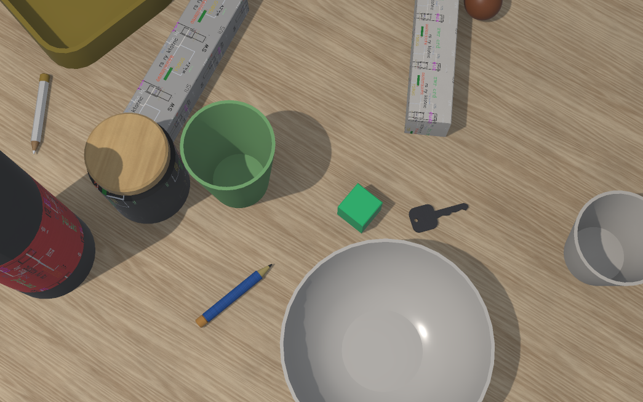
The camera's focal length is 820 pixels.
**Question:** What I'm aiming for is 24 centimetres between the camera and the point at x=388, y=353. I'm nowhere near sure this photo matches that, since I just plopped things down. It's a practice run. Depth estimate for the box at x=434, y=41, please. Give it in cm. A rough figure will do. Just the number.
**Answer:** 81

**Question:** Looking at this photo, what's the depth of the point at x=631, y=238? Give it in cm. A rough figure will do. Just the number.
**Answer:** 77

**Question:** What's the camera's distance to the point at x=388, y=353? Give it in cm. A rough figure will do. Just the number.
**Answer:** 77

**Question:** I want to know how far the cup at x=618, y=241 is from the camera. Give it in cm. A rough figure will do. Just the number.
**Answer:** 79

